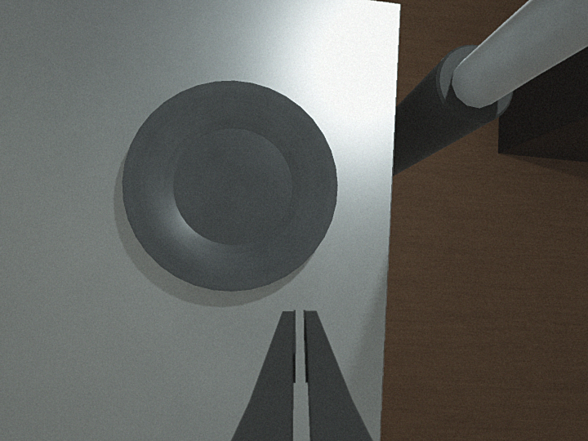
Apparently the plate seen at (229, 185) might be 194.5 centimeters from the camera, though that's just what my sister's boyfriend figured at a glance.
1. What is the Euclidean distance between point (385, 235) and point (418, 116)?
16.5 centimeters
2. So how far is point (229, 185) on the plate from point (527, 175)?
143.1 centimeters
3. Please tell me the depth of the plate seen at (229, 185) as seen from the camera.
41.4 centimeters
